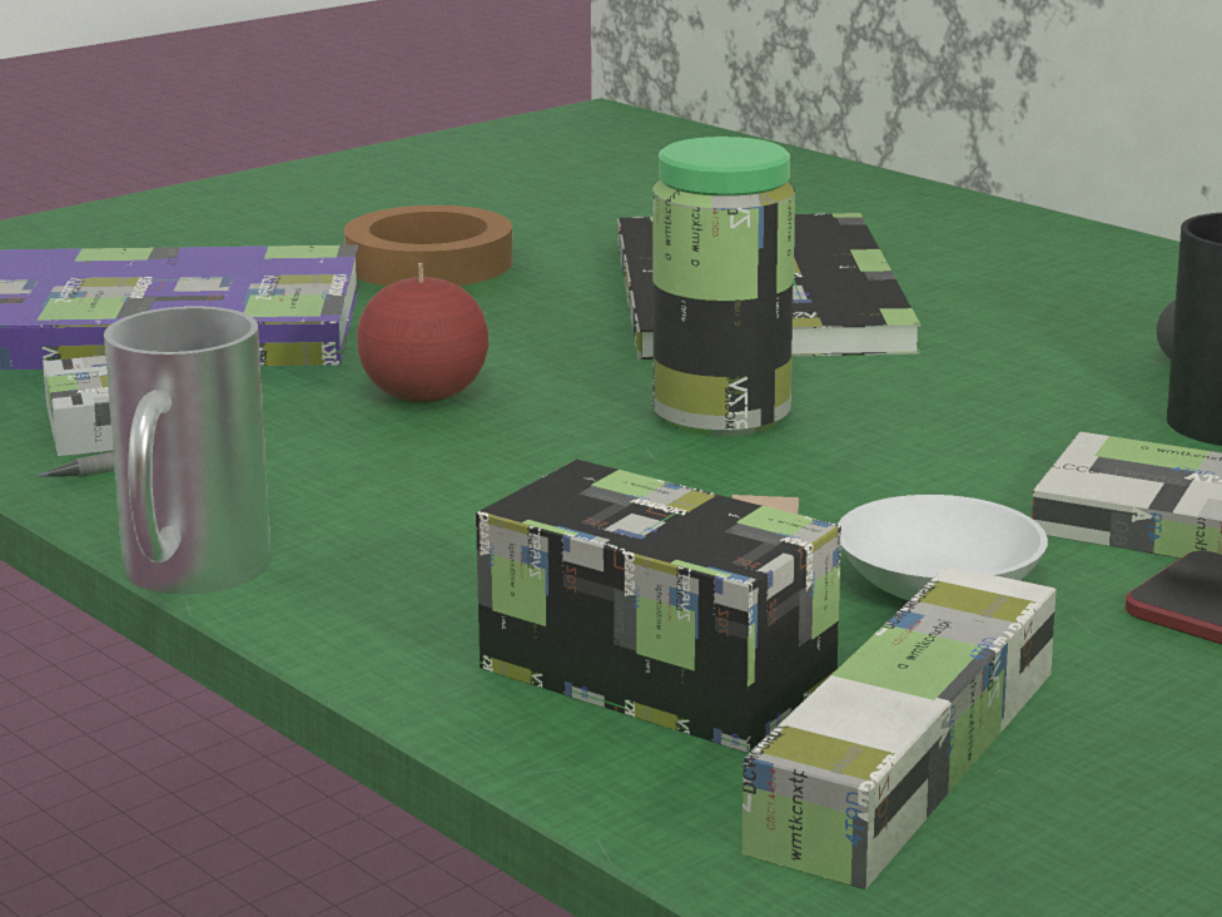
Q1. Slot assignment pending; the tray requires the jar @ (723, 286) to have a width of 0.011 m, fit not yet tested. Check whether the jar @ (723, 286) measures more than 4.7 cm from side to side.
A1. Yes.

